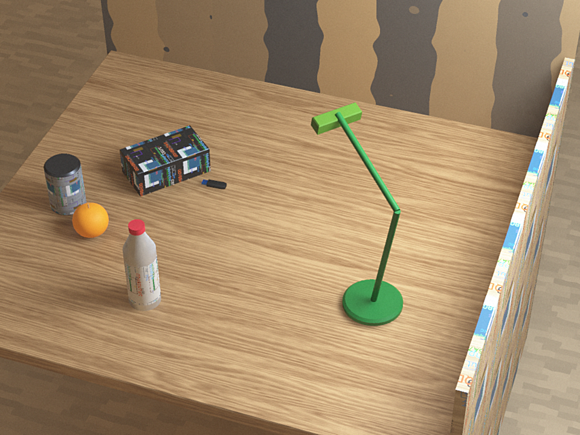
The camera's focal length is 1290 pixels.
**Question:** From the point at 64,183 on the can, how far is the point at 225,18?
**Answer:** 0.58 metres

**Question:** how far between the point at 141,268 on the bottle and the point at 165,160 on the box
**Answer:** 0.37 metres

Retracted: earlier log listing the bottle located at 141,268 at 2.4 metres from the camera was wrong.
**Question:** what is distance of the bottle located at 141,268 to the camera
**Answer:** 2.37 metres

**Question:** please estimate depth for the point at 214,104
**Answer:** 2.92 metres

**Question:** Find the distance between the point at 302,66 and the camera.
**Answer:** 2.91 metres

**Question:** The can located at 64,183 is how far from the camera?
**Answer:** 2.59 metres

